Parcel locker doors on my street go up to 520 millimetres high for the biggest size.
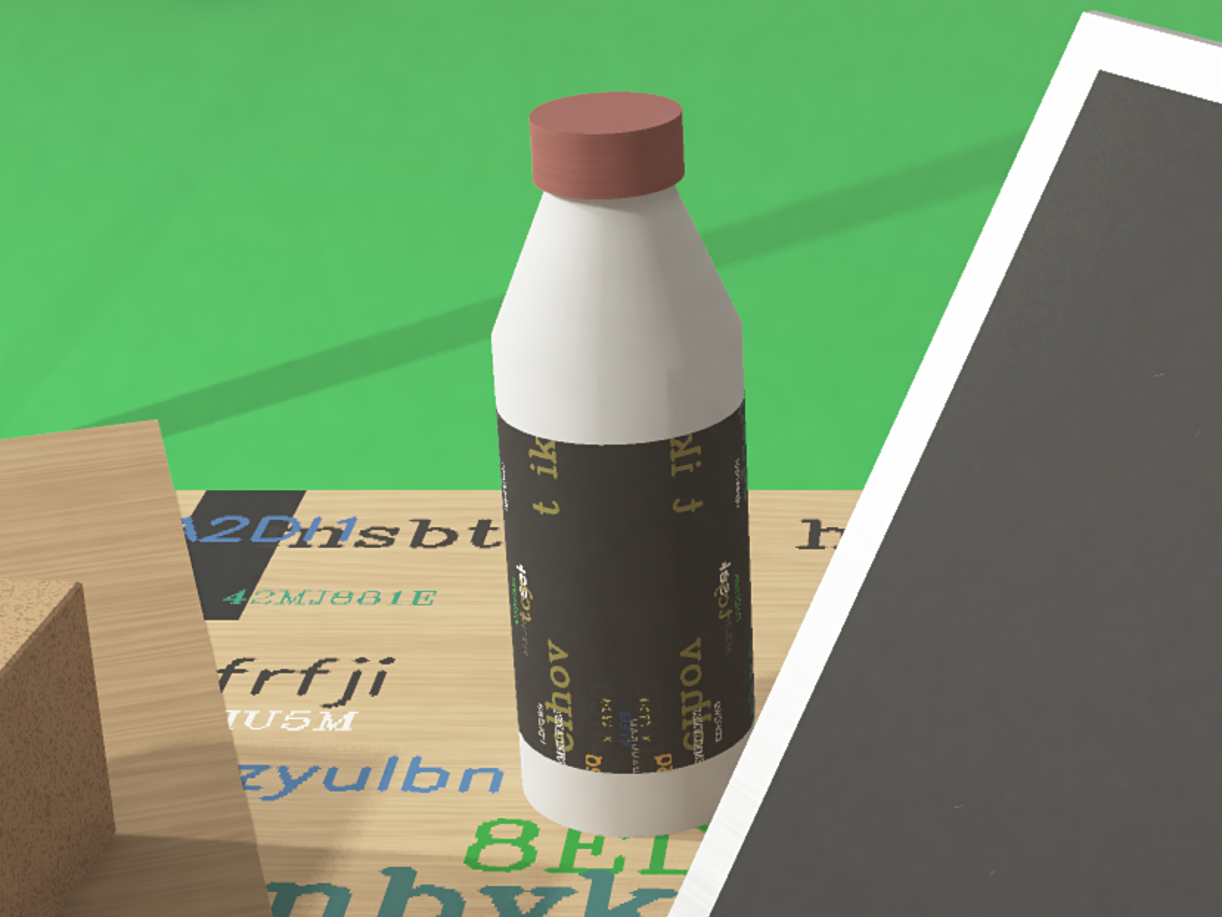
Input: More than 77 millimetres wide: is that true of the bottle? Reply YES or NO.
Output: NO
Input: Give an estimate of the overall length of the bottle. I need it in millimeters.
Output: 153 millimetres
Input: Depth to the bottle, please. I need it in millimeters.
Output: 542 millimetres
